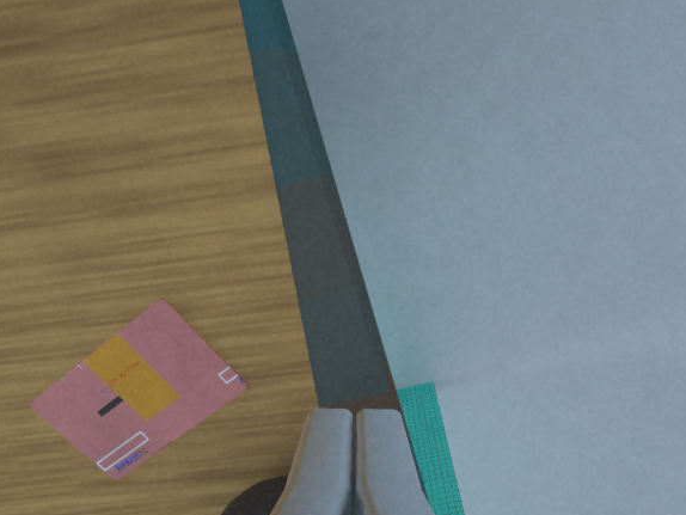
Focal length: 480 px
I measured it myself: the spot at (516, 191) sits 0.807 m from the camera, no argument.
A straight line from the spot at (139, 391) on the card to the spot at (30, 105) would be 0.122 m long.
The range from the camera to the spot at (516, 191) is 0.807 m.
